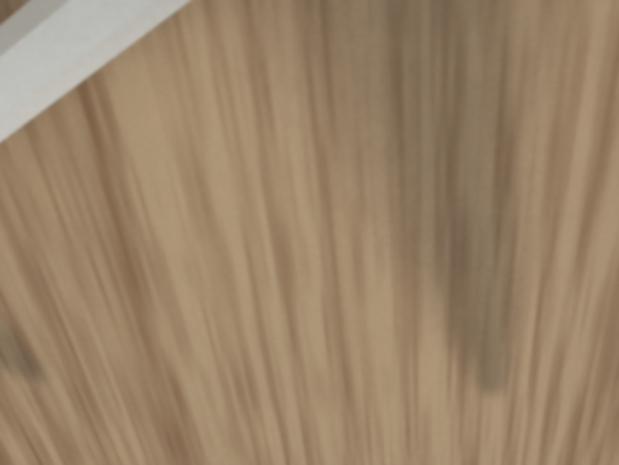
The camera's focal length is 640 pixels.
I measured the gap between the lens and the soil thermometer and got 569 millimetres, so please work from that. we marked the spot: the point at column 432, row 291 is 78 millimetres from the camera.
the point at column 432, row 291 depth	78 millimetres
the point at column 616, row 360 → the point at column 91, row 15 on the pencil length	75 millimetres
